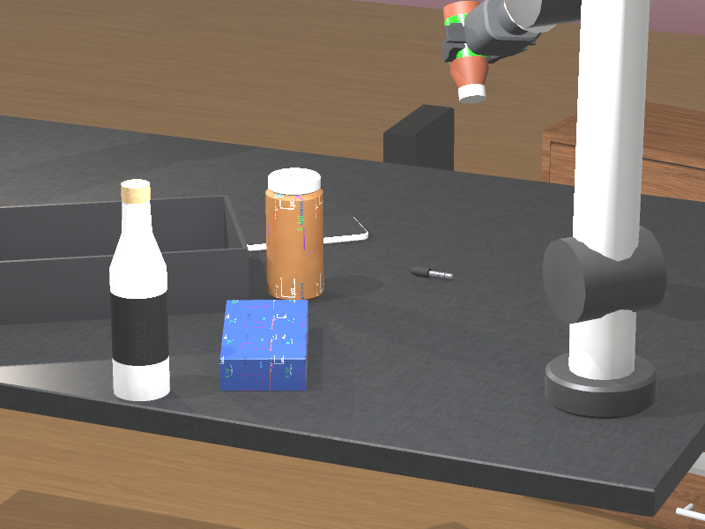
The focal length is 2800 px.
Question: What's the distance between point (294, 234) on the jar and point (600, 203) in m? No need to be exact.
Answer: 0.5

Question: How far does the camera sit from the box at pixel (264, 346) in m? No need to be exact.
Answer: 3

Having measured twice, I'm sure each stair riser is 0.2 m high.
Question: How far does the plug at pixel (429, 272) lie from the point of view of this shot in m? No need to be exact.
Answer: 3.3

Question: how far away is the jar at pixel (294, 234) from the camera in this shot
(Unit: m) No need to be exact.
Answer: 3.2

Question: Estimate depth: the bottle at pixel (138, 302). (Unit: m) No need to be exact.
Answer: 2.9

